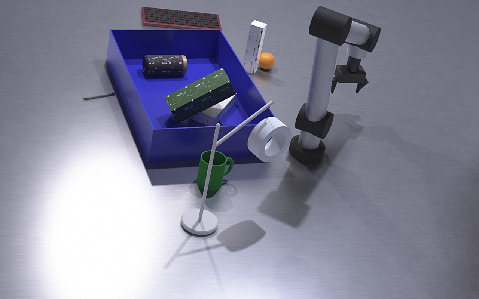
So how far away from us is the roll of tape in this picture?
around 2.42 m
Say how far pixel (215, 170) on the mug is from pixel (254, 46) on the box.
around 0.73 m
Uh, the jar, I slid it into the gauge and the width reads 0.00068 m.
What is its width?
0.00068 m can't be right. It looks like about 0.07 m.
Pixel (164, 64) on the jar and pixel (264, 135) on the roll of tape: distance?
around 0.78 m
